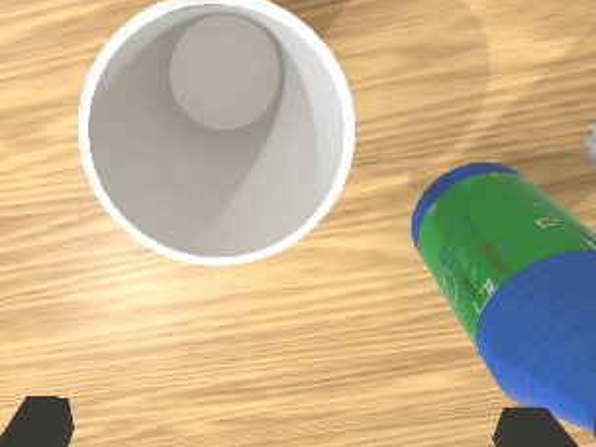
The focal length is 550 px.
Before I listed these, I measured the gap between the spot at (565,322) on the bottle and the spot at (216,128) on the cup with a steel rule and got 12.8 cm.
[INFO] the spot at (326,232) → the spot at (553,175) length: 8.8 cm
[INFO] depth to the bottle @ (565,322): 14.5 cm
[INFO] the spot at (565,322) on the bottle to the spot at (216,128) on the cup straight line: 12.8 cm
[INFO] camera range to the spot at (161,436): 27.3 cm
